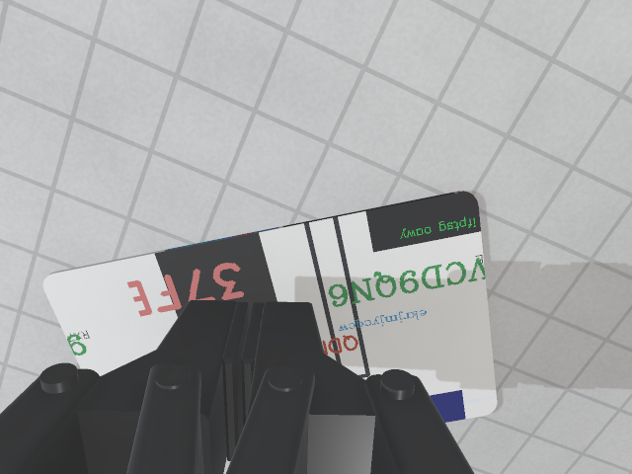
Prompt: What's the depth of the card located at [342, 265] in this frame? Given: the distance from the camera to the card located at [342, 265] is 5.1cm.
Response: I'll go with the given 5.1cm.

